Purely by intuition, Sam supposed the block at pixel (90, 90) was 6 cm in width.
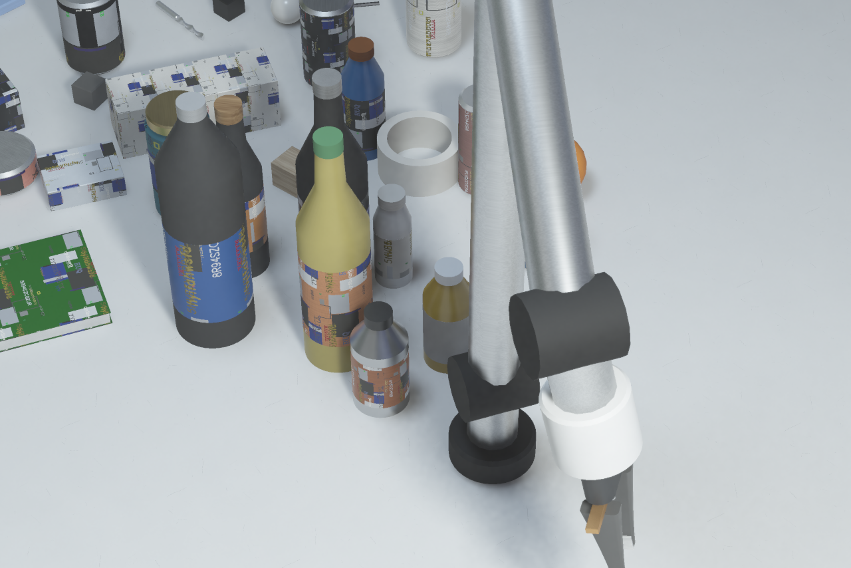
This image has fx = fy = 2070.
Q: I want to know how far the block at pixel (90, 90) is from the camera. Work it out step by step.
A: Real size ≈ 4.5 cm
Endpoints: (72, 83), (107, 97)
Size in the image = √((107 − 72)² + (97 − 83)²) = 38 px
Distance = focal length × real size ÷ size in the image = 2070 × 4.5 ÷ 38 = 245.1 cm
